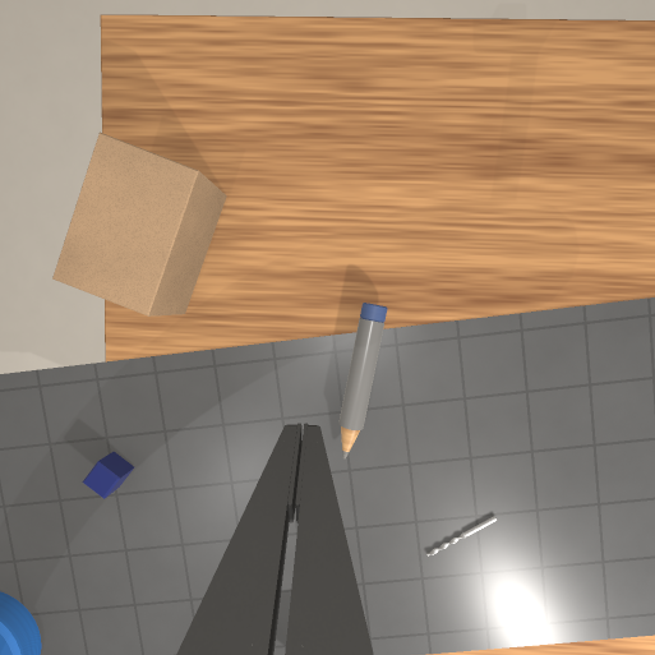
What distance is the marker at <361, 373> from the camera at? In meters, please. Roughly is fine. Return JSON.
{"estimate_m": 0.25}

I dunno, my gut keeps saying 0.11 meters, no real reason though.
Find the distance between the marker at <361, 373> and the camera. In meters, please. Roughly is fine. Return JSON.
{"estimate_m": 0.25}

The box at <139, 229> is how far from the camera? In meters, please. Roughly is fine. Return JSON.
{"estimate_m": 0.22}

